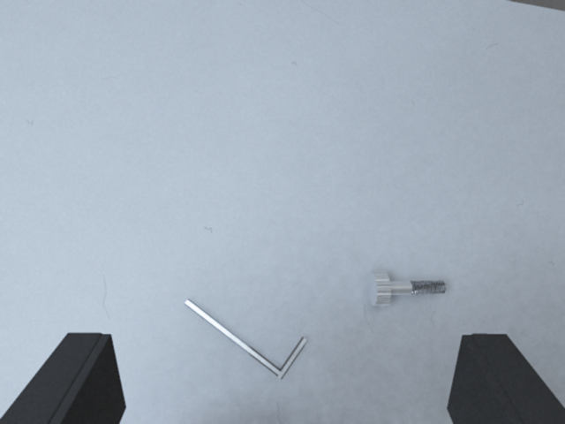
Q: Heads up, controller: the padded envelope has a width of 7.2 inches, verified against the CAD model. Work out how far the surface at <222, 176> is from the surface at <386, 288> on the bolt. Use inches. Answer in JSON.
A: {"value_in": 4.6}
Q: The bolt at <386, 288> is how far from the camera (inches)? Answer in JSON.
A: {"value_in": 9.2}
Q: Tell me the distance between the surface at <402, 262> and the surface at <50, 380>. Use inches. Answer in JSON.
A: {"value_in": 8.2}
